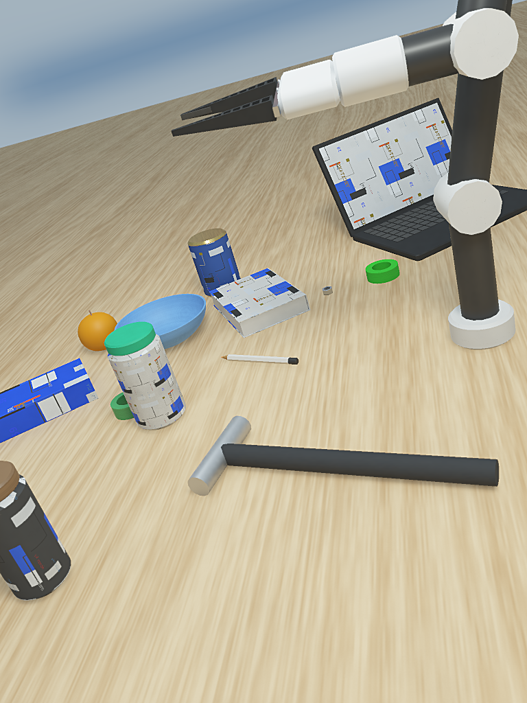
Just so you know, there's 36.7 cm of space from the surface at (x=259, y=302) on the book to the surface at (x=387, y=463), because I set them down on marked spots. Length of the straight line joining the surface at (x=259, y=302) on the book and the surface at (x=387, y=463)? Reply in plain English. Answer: Straight line: 36.7 cm.
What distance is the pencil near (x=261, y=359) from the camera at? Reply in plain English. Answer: The camera is 71.1 cm from the pencil near (x=261, y=359).
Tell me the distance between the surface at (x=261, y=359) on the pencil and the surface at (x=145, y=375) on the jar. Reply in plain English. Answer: 14.6 cm
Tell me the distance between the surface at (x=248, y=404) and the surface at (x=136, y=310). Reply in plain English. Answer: I get 29.1 cm.
